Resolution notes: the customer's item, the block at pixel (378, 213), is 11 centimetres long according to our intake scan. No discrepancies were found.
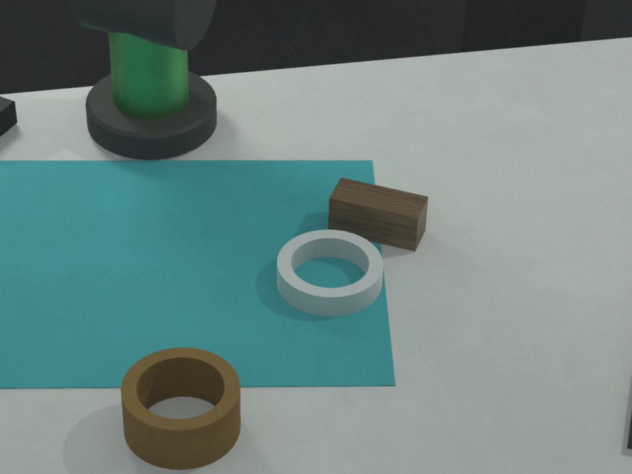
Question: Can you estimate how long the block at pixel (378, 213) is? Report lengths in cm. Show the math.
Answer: Physical size ≈ 11.0 cm (your figure)
There's nothing to calculate: the length is 11.0 cm.
